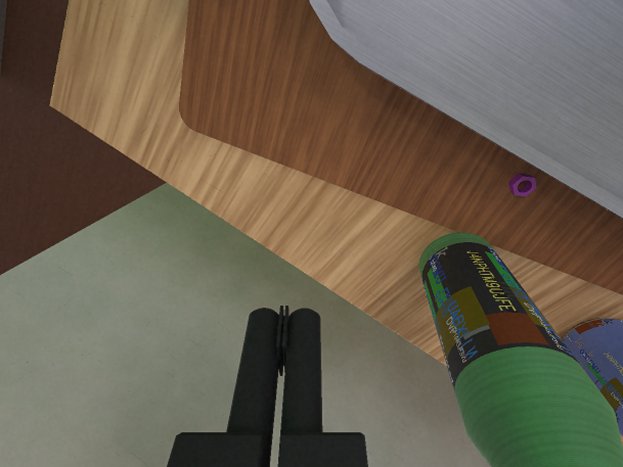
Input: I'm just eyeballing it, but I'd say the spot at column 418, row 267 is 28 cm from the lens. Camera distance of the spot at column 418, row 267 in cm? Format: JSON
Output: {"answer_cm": 23.8}
